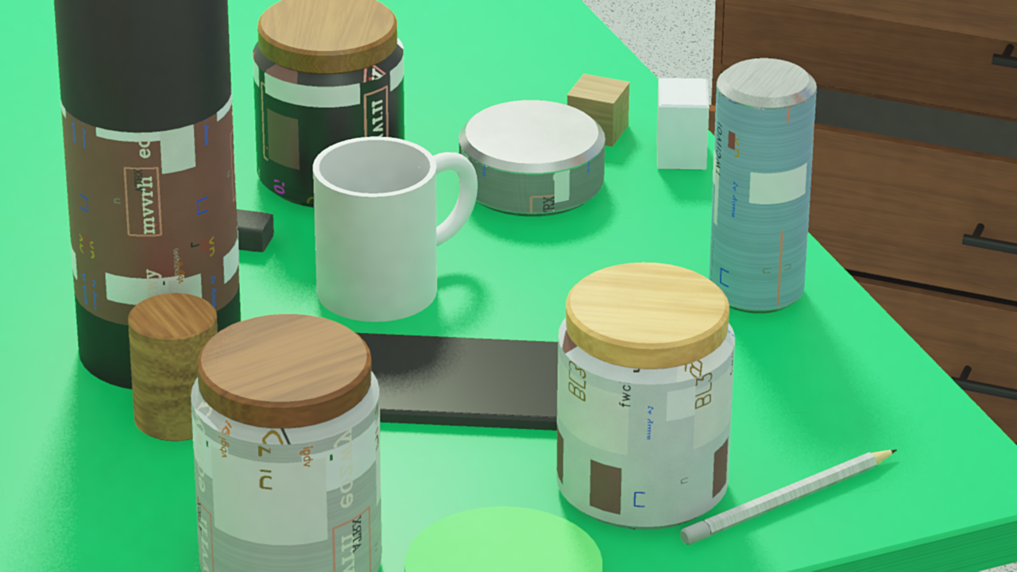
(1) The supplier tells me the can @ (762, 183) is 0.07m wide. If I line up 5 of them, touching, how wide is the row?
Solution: That would be 0.35m.
